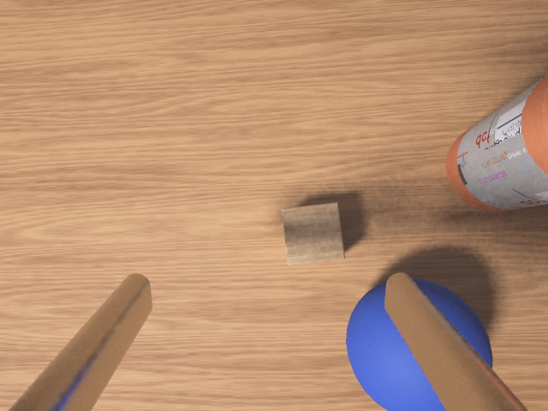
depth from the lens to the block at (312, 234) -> 18.2 centimeters.
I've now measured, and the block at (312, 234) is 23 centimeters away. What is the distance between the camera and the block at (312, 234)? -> 23 centimeters.
